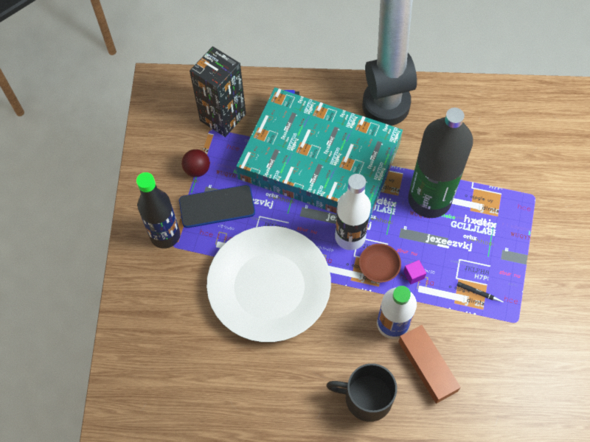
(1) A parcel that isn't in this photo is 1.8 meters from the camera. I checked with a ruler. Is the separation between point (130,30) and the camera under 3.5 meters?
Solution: yes
